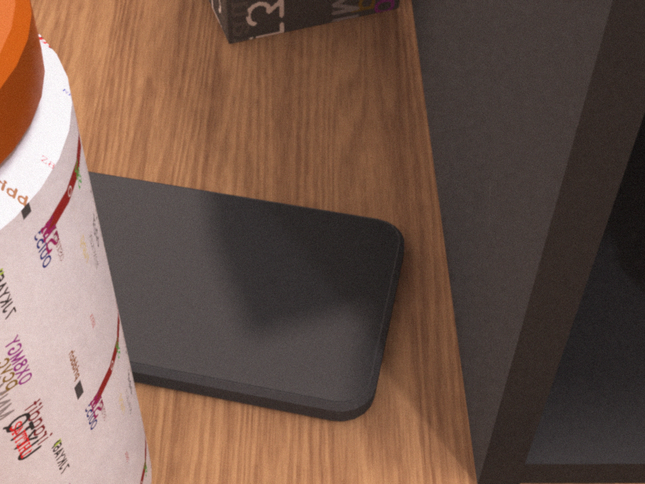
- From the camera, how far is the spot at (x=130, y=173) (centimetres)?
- 33.6 cm
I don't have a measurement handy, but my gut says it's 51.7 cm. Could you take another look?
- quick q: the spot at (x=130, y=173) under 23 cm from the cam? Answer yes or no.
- no
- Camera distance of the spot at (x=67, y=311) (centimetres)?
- 17.4 cm
